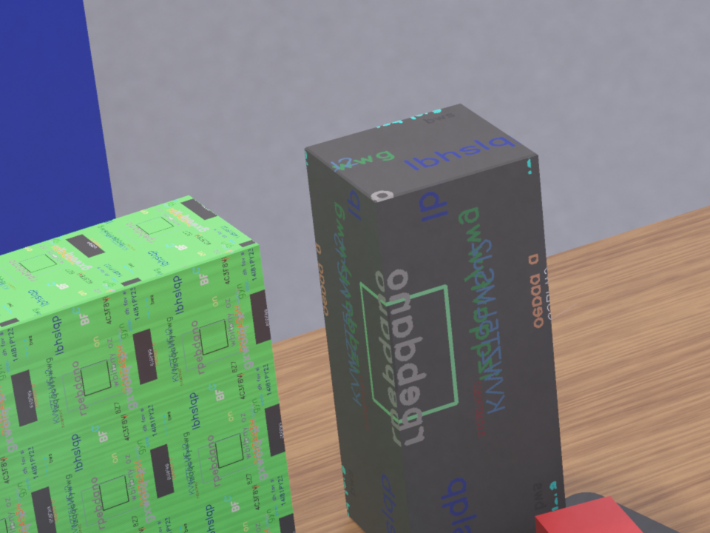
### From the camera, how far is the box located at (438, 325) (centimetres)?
Roughly 119.5 cm from the viewpoint.

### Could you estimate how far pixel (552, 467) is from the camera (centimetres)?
I'd say 125 cm.

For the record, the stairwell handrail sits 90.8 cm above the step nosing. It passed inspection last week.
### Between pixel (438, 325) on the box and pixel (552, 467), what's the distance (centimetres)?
roughly 9.9 cm

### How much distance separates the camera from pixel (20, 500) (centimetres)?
Estimated at 108.7 cm.

